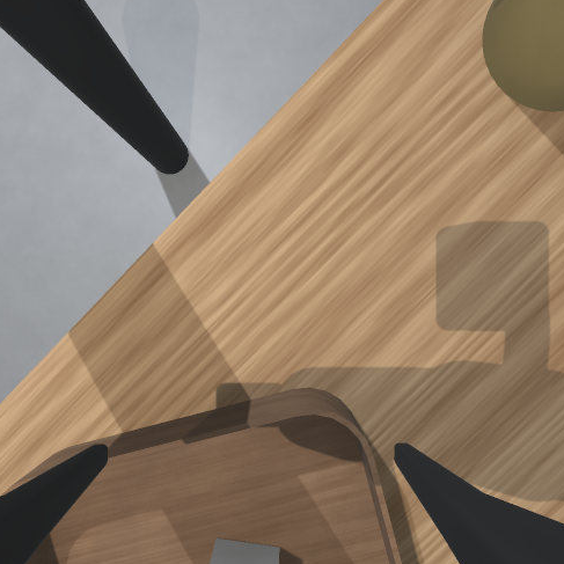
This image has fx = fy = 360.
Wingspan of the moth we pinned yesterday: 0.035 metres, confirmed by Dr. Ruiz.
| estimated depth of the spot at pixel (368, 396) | 0.2 metres |
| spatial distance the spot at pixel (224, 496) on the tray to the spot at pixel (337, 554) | 0.071 metres |
